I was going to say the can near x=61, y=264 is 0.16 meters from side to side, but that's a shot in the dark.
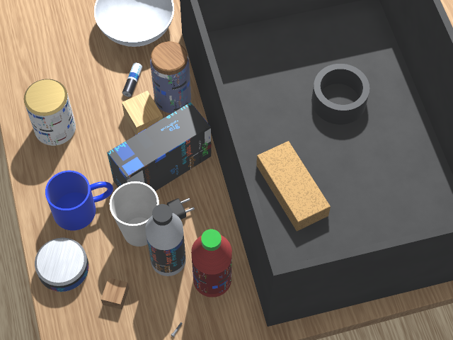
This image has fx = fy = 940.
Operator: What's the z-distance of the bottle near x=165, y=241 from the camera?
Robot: Around 1.45 meters.
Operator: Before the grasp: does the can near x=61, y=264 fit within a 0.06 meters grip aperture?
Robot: Nope
